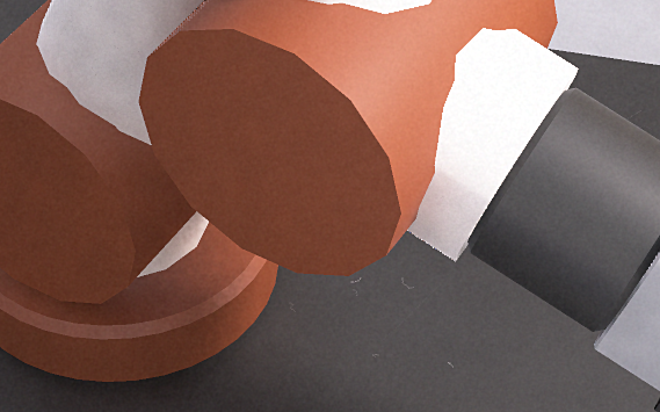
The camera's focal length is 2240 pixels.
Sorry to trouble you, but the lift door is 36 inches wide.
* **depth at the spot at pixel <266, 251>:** 32 inches
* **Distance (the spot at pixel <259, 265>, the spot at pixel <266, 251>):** 6 inches
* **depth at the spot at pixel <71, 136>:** 34 inches
